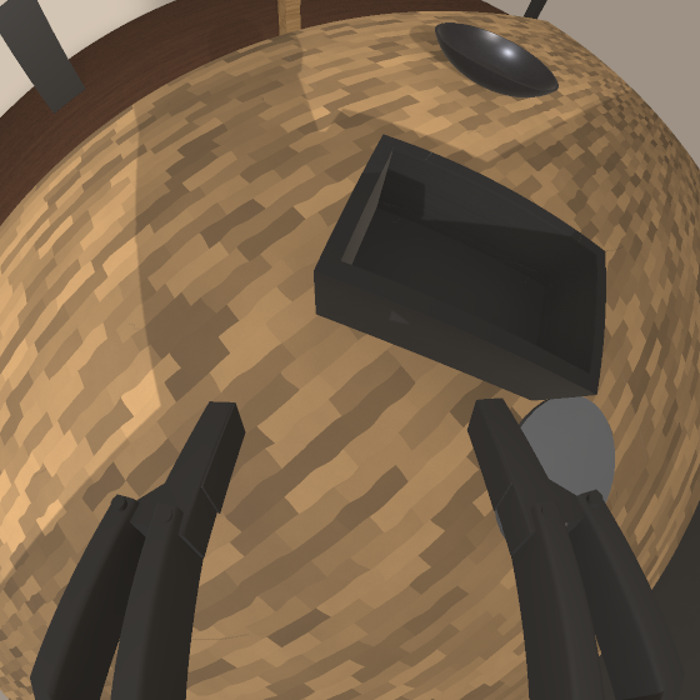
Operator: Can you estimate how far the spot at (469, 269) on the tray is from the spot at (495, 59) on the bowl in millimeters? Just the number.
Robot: 292
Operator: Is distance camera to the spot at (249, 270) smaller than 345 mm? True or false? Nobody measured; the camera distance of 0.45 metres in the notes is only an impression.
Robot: True.
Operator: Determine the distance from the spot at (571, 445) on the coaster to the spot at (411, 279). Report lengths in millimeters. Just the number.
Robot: 135
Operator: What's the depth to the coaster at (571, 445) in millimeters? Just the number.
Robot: 146
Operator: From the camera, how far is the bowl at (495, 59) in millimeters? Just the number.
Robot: 211
